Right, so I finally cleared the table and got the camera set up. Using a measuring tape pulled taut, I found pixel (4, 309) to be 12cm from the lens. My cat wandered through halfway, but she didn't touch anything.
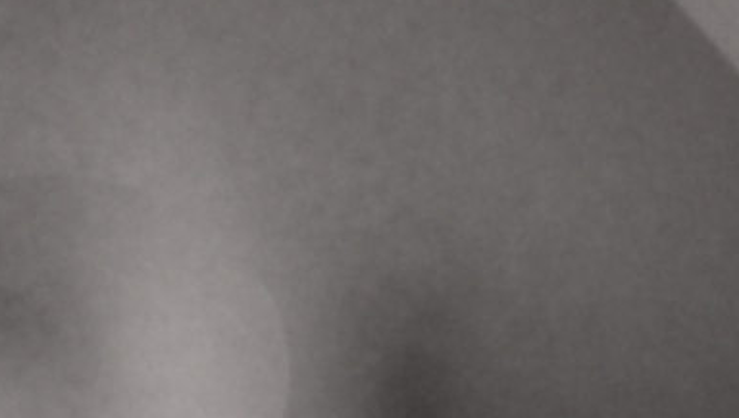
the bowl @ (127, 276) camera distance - 12.2cm
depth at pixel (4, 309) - 12cm
